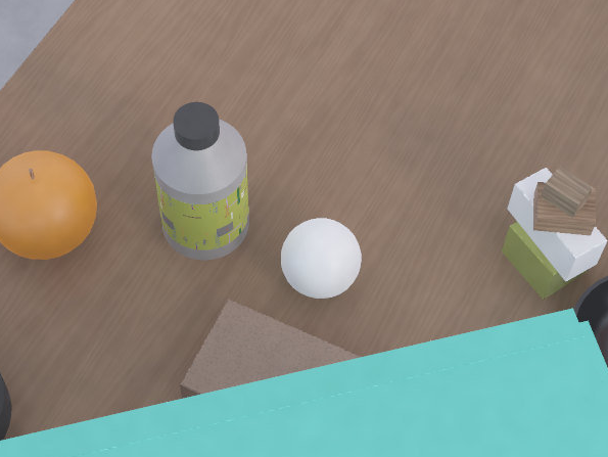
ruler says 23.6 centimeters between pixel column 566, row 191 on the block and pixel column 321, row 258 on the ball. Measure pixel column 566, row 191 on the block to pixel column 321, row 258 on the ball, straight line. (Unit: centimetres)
23.6
